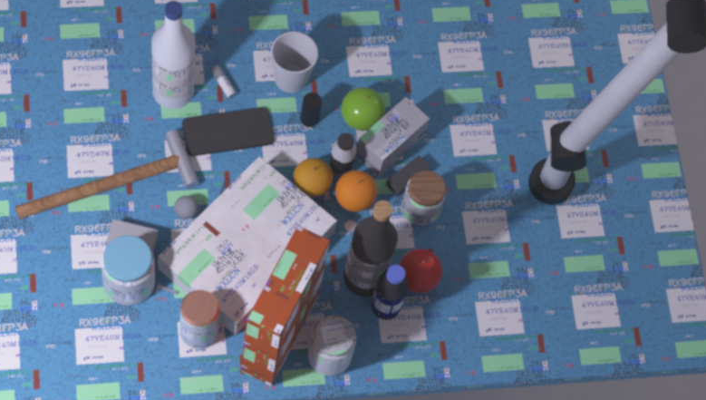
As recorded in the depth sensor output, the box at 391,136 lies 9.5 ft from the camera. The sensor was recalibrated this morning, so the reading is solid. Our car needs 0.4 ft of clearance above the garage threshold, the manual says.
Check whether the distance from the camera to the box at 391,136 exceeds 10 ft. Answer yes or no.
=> No
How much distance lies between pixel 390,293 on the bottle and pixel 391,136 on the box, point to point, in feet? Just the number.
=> 1
